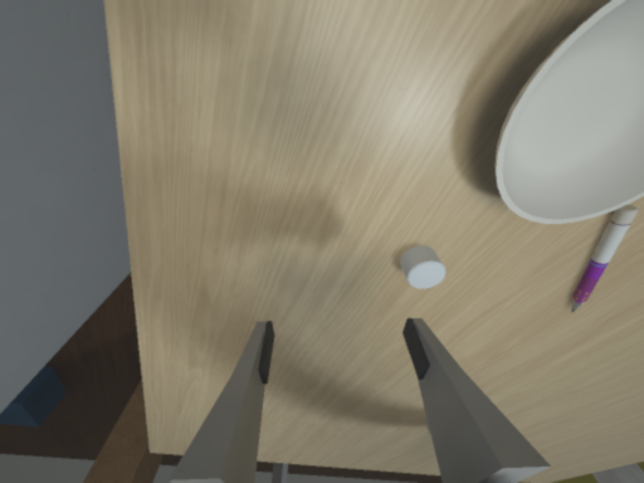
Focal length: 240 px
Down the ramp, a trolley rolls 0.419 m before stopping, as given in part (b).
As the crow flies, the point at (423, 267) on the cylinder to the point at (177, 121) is 0.174 m.
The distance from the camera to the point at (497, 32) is 0.108 m.
